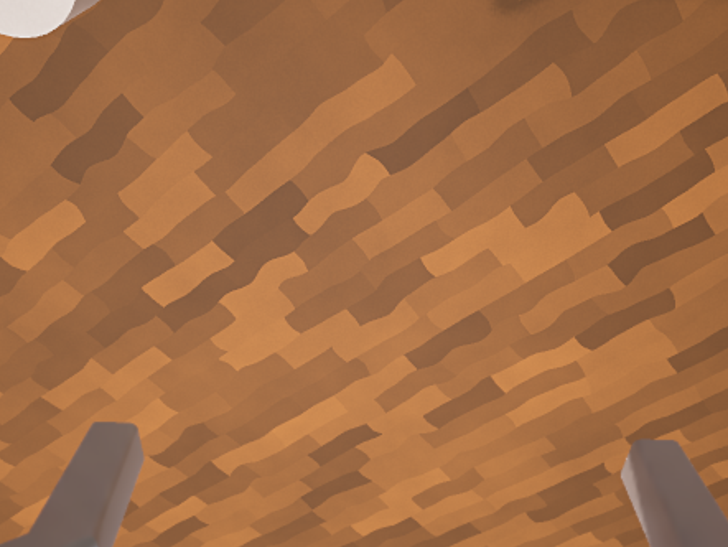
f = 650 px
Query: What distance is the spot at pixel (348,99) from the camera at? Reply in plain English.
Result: Estimated at 8.7 inches.
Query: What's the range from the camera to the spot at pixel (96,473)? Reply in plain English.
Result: About 4 inches.
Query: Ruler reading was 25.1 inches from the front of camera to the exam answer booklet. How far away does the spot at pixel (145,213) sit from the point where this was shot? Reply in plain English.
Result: Maybe 9.6 inches.
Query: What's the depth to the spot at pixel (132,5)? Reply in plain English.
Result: Around 8 inches.
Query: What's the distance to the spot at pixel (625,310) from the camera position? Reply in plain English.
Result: The spot at pixel (625,310) sits about 10.6 inches away.
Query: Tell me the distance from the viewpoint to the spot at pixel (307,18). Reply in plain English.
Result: Its depth is about 8.1 inches.
